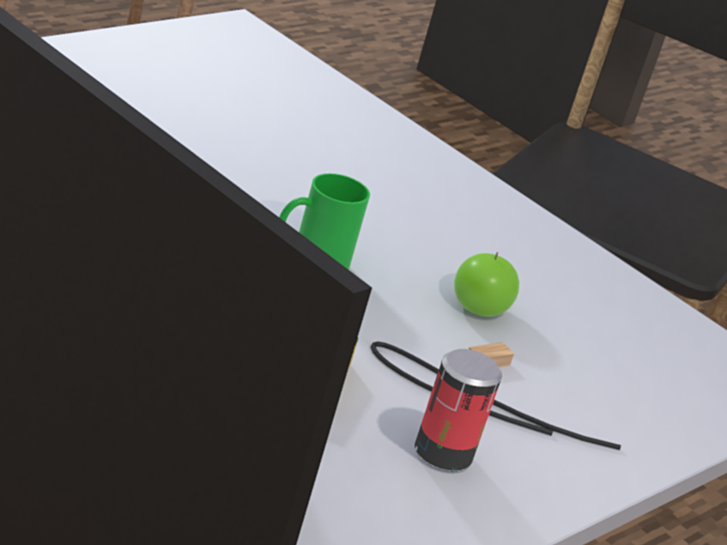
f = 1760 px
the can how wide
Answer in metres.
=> about 0.07 metres
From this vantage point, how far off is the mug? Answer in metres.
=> about 2.14 metres
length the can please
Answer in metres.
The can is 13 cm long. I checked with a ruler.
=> 0.13 metres
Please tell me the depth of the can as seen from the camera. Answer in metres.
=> about 1.8 metres
